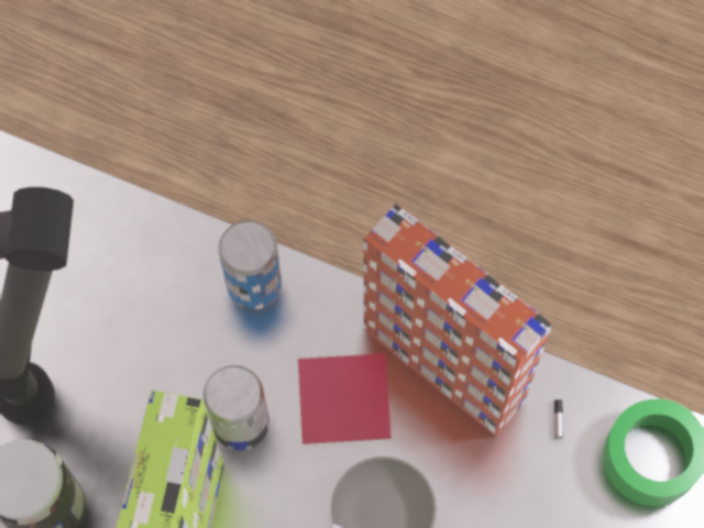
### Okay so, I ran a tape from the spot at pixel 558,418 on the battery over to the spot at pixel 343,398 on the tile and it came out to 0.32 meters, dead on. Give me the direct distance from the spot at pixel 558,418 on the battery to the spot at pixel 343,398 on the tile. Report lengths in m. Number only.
0.32

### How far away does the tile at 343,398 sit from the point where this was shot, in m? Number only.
2.38

